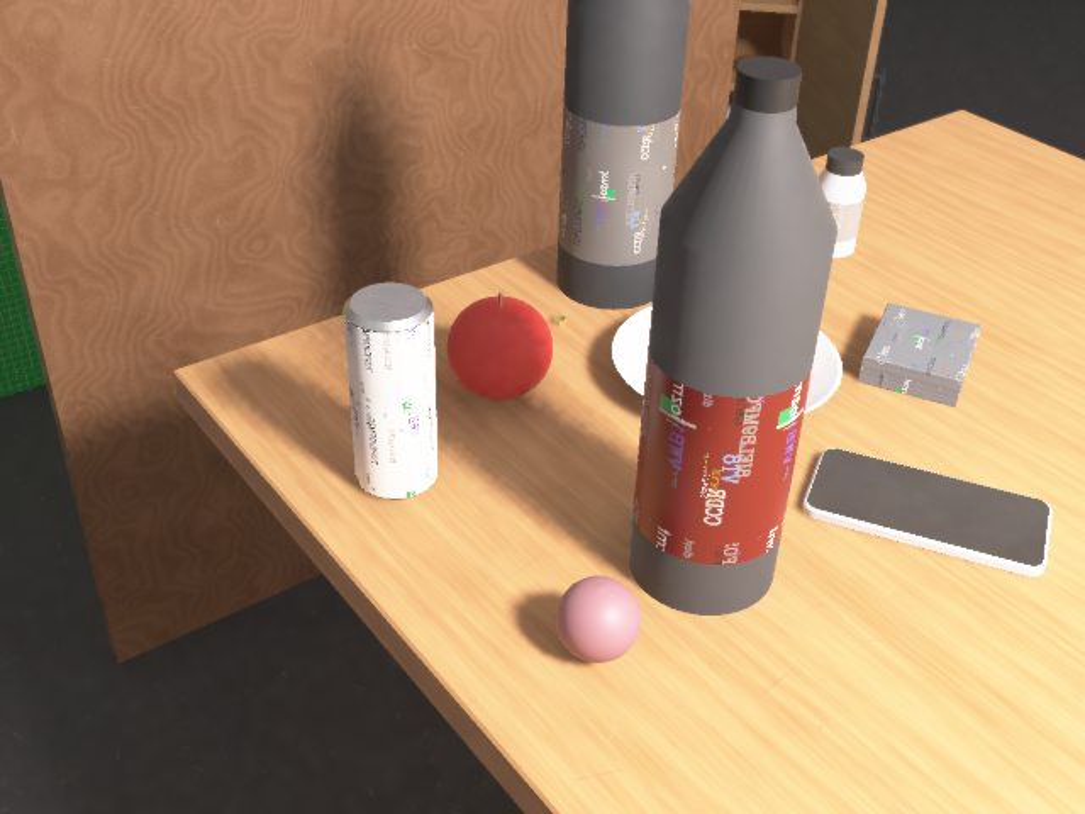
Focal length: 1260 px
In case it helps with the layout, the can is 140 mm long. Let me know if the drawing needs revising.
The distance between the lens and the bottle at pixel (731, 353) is 632 mm.
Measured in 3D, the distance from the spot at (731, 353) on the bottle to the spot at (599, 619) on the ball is 162 mm.
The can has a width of 52 mm.
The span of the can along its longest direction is 140 mm.
